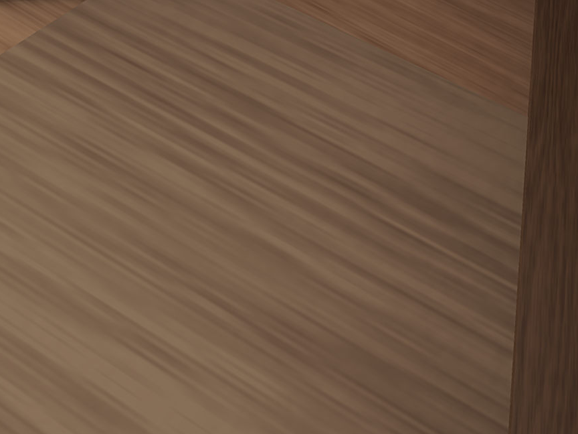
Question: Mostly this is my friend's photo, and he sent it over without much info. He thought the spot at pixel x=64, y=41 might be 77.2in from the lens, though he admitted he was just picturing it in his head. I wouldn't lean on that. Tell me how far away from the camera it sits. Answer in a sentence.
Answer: The camera sees the spot at pixel x=64, y=41 at a depth of 23.7in.

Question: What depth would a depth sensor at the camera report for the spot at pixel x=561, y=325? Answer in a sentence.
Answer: The spot at pixel x=561, y=325 is at a depth of 18.3in.

